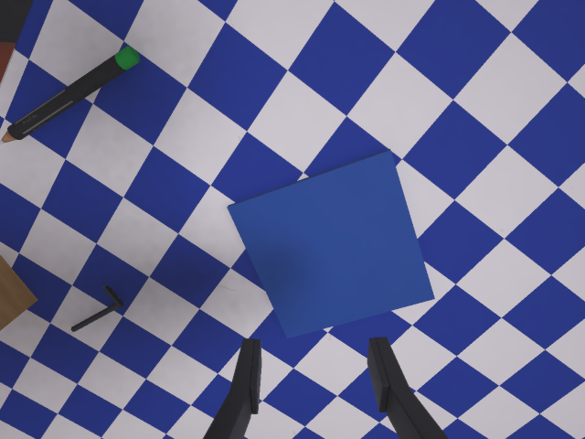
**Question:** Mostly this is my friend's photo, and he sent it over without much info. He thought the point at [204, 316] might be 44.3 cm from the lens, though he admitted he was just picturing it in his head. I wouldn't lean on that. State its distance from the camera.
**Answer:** roughly 26.3 cm

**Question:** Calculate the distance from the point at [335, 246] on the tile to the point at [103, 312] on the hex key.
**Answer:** roughly 16.3 cm

